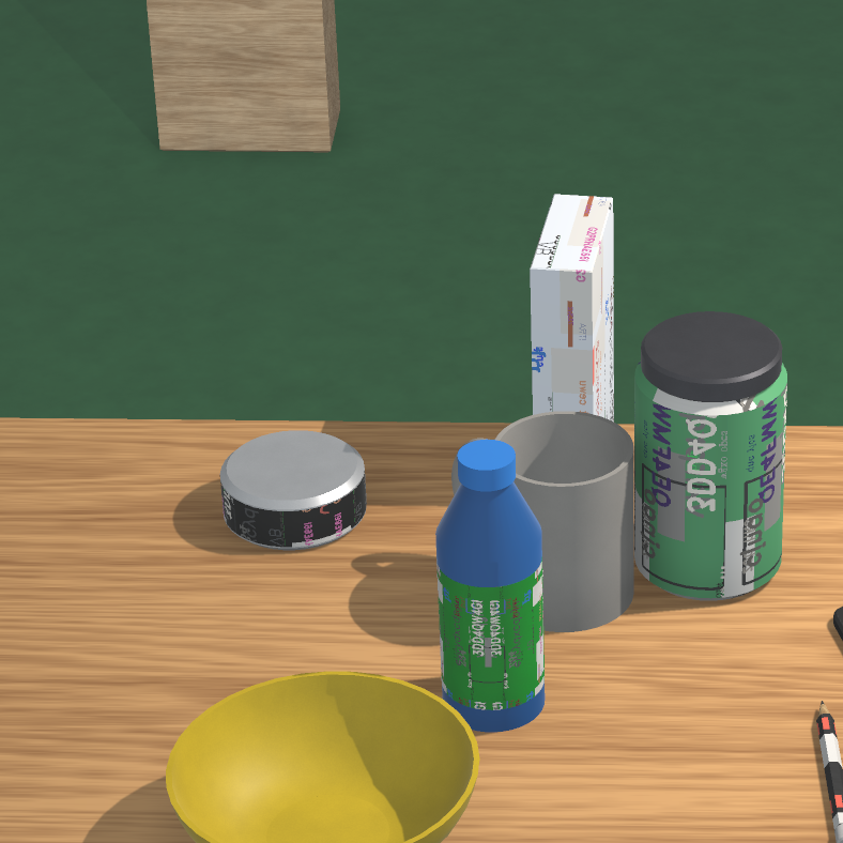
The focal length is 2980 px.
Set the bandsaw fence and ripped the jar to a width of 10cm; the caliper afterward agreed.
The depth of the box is 204cm.
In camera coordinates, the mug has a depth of 195cm.
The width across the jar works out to 10cm.
